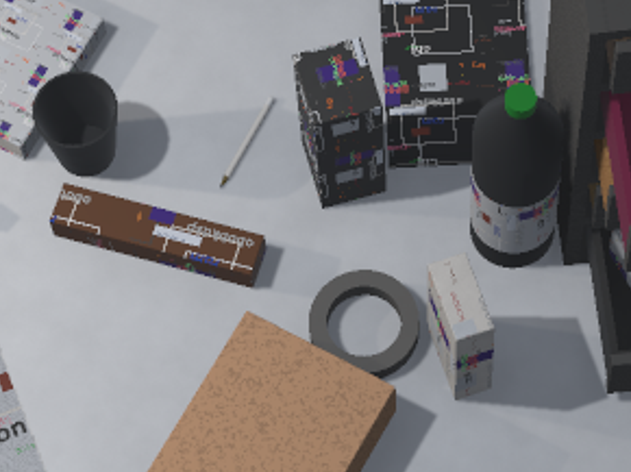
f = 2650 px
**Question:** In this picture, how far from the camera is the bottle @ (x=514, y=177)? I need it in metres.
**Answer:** 2.52

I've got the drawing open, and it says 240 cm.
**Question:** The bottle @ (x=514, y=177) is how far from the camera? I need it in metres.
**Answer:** 2.4

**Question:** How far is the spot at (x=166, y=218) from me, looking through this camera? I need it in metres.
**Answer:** 2.59

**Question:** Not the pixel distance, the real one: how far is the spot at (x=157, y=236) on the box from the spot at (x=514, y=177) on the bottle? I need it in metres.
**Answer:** 0.39

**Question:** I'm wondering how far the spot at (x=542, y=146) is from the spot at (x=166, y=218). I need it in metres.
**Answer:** 0.41

